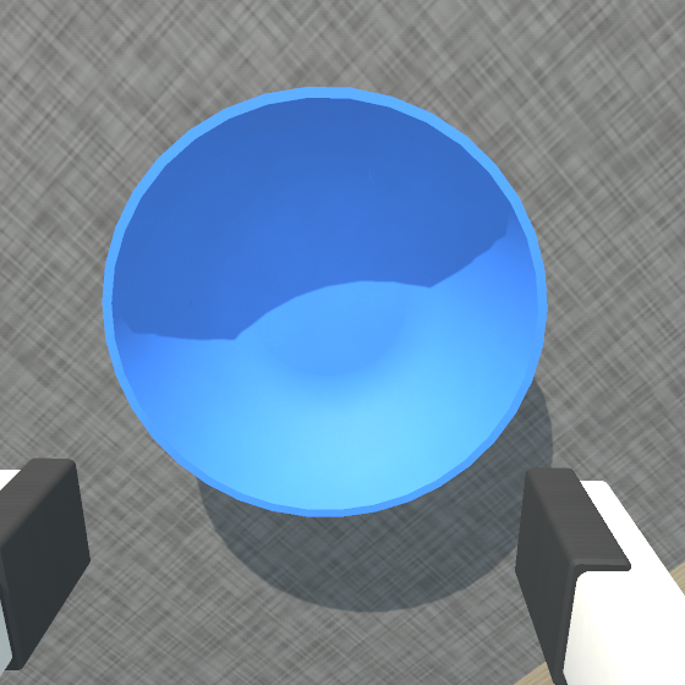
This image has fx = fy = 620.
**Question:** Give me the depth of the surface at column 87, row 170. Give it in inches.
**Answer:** about 8.9 in

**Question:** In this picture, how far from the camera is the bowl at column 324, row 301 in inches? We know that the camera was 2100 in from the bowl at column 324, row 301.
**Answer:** Roughly 9.3 in. The 2100 in figure must have the wrong number or unit.

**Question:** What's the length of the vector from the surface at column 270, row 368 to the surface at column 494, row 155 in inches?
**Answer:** about 4.6 in

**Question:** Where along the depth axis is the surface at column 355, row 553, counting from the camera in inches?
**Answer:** about 10.9 in

